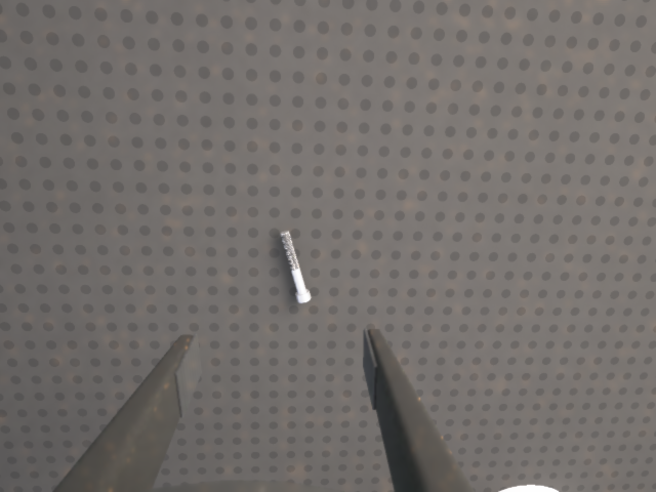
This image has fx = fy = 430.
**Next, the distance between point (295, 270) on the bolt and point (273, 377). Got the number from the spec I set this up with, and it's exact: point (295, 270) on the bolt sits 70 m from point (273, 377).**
Roughly 70 mm. The 70 m figure must have the wrong number or unit.

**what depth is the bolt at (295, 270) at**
223 mm.

